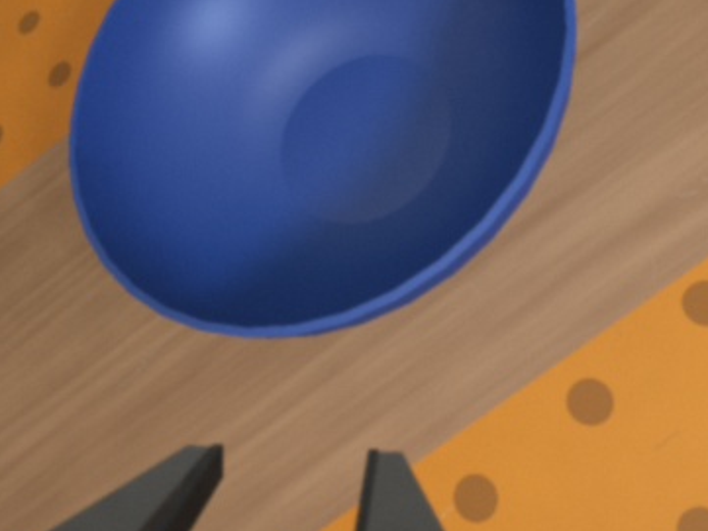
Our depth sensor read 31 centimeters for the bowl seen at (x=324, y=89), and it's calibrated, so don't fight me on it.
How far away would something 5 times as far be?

That comes to 155 centimeters.

